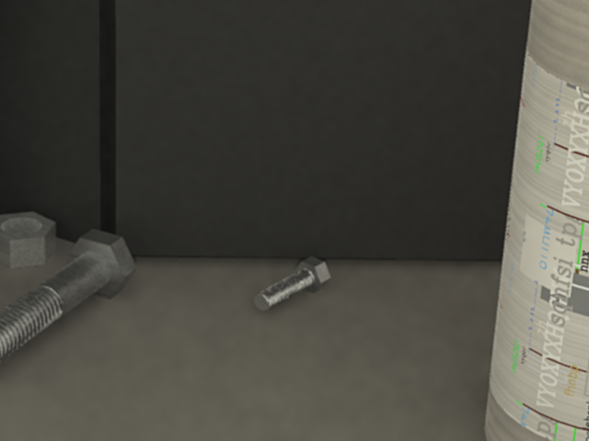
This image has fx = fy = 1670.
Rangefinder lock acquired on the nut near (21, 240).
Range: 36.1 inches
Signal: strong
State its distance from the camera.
36.1 inches
